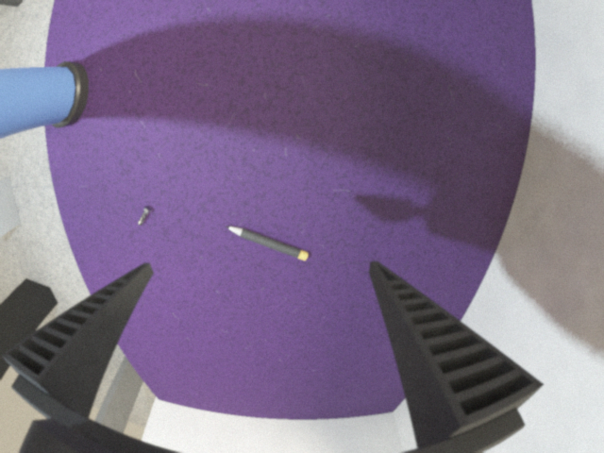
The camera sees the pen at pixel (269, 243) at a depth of 281mm.
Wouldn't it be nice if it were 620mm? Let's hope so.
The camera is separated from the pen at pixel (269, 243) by 281mm.
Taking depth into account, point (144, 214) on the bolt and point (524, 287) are 516mm apart.
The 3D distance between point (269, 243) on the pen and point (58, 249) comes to 1806mm.
